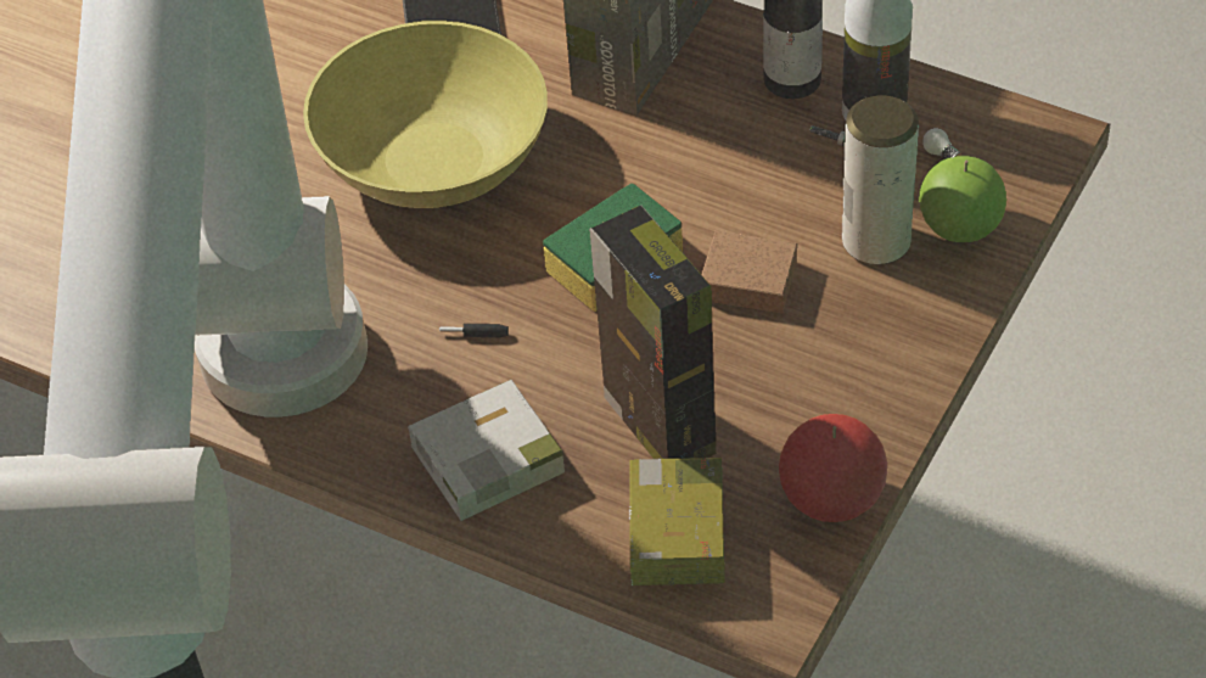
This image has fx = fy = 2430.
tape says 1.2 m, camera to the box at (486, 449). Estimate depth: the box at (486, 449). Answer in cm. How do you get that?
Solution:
Depth ≈ 120.0 cm (your figure)
No estimate is needed, so the answer is 120.0 cm.
